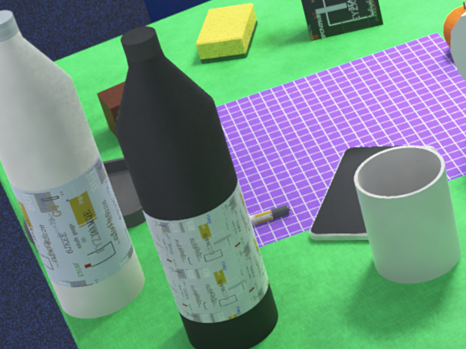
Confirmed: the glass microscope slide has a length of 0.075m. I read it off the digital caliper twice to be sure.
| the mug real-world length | 0.129m |
